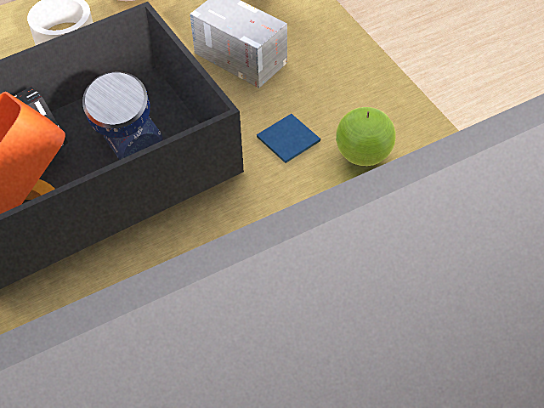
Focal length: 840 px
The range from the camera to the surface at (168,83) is 1260 mm.
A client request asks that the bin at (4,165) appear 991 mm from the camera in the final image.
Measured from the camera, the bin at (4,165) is 989 mm away.
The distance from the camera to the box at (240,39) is 1206 mm.
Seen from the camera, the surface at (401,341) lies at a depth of 654 mm.
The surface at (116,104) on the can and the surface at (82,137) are 136 mm apart.
